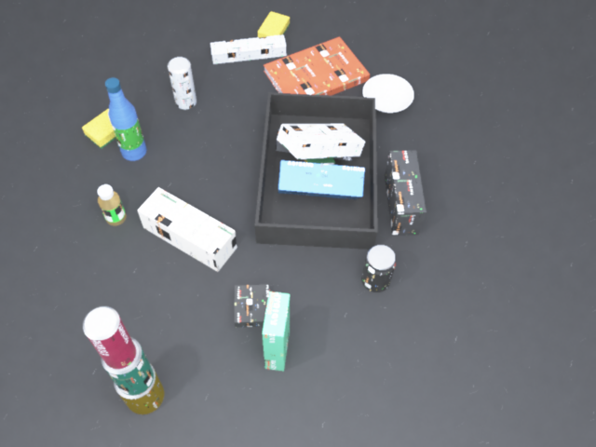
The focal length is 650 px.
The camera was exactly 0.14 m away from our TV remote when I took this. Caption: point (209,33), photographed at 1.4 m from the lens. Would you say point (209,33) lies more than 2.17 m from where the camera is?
No.
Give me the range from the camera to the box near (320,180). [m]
Roughly 1.1 m.
